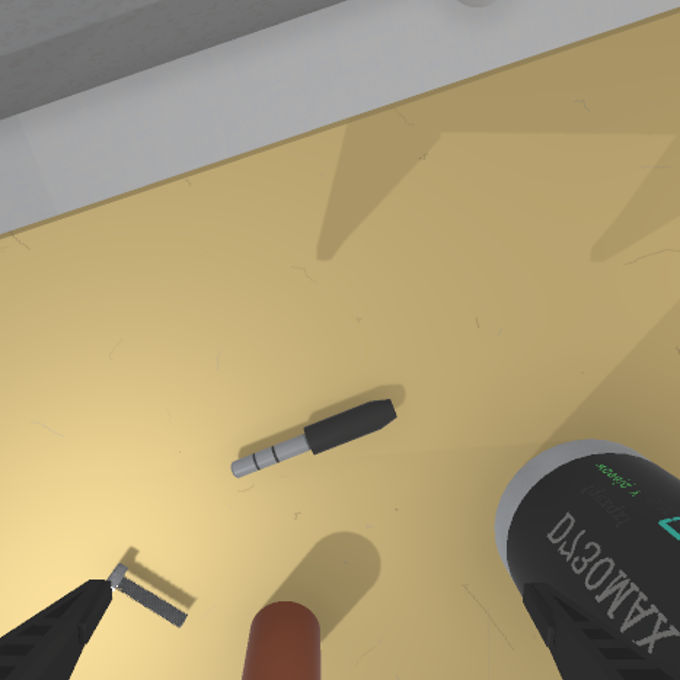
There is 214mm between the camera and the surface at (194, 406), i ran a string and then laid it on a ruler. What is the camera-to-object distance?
214mm.
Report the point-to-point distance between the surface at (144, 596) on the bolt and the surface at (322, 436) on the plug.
93mm.
